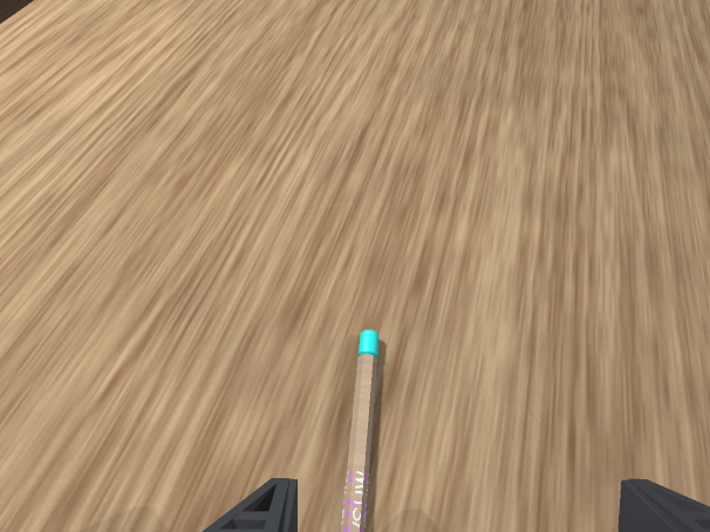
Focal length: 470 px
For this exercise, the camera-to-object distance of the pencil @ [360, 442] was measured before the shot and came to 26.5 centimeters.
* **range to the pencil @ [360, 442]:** 26.5 centimeters.
